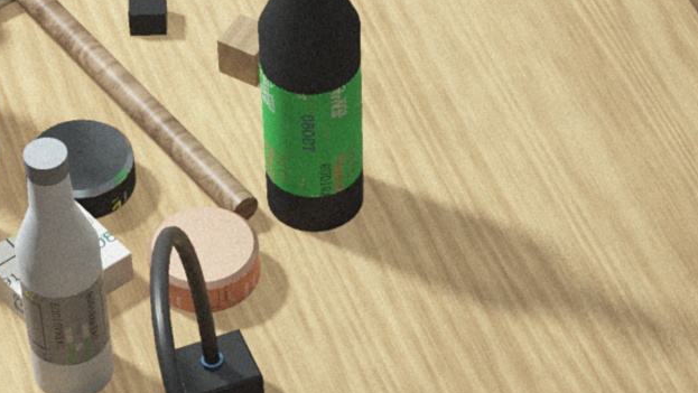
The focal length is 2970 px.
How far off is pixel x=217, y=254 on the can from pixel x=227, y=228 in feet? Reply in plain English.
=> The vector from pixel x=217, y=254 on the can to pixel x=227, y=228 has a length of 0.1 ft.
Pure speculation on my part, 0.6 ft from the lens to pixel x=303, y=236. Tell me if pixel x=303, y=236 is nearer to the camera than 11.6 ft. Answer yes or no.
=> yes
